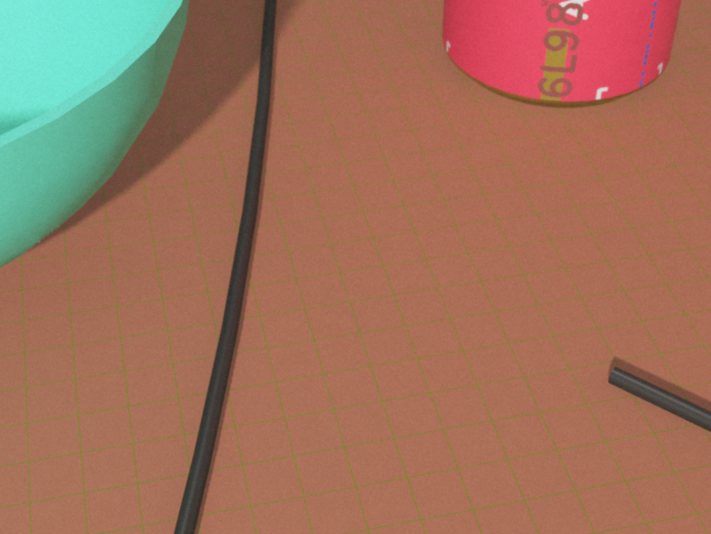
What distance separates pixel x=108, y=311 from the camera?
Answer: 27.7 centimeters
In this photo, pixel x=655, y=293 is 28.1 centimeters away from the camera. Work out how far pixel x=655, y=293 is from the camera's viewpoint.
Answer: 28.1 centimeters
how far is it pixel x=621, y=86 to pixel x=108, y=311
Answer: 15.2 centimeters
